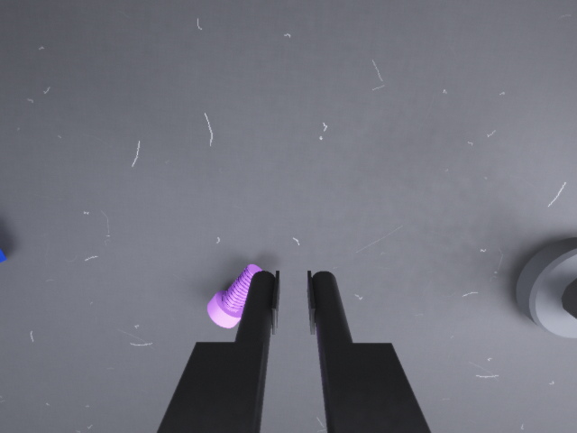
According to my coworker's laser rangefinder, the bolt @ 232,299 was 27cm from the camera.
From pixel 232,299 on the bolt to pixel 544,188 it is 27.7cm.
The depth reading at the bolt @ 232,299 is 27cm.
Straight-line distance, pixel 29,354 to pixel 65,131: 23.6cm.
